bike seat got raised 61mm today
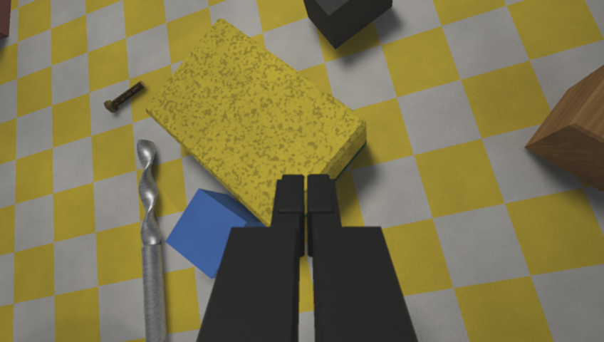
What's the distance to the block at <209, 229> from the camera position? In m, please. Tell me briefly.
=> Depth: 0.141 metres.
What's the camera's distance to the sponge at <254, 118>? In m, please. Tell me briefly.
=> About 0.143 metres from the camera.
